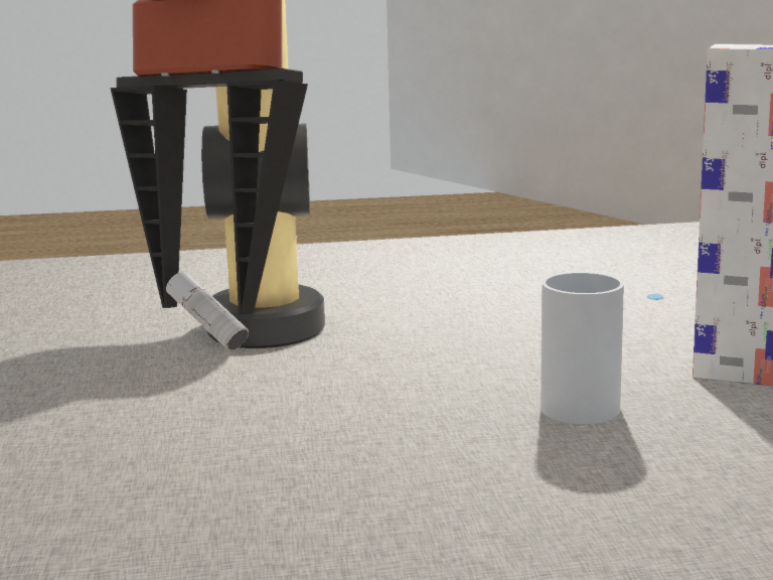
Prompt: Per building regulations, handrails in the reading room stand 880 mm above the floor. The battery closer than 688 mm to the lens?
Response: yes

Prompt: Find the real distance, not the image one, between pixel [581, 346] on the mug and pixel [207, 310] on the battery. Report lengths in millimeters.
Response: around 394 mm

